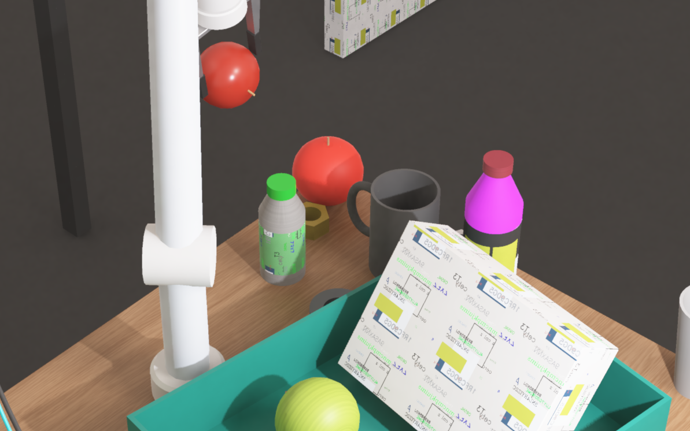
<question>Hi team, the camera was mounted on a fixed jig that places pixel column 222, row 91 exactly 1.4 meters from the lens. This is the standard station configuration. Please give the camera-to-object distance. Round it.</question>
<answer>1.4 meters</answer>
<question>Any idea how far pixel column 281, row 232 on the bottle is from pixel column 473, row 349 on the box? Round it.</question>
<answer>Around 0.2 meters</answer>
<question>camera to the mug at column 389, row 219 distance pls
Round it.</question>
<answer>Around 1.3 meters</answer>
